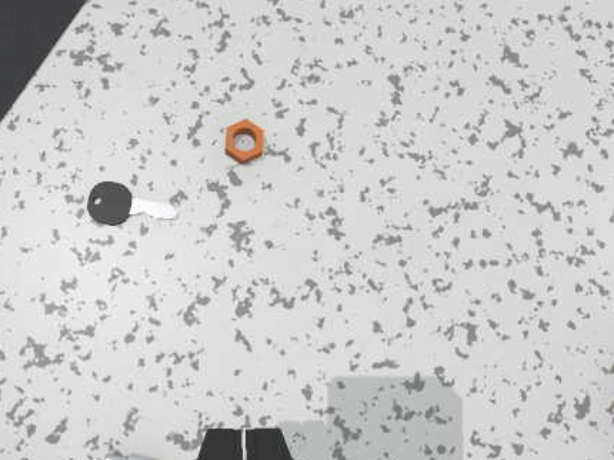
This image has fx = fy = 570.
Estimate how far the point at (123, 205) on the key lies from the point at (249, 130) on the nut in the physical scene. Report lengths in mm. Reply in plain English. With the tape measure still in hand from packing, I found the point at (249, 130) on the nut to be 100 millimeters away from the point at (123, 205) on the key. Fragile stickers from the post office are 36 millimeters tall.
Straight-line distance, the point at (249, 130) on the nut to the point at (123, 205) on the key: 100 millimeters.
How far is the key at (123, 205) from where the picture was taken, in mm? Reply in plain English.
Along the camera's viewing axis, the key at (123, 205) is 374 millimeters out.
